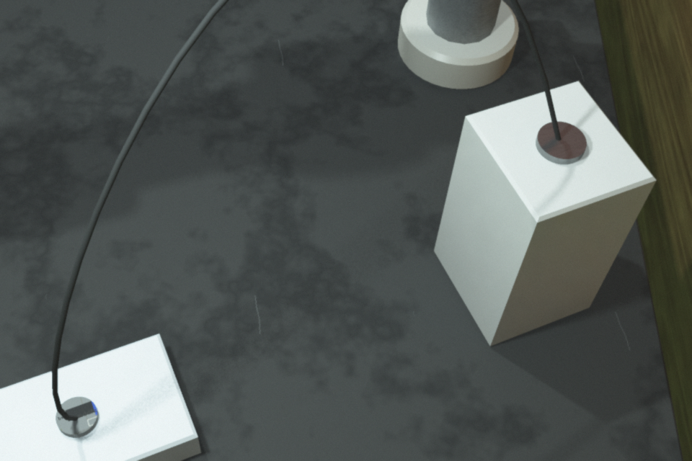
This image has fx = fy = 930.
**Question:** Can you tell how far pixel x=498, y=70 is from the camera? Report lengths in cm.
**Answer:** 77.1 centimeters

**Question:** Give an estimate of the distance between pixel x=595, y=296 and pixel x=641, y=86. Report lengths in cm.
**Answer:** 69.2 centimeters

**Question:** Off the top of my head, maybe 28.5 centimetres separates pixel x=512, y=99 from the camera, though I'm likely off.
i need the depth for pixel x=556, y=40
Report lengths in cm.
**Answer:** 81.7 centimeters

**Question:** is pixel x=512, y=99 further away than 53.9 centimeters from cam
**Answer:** yes

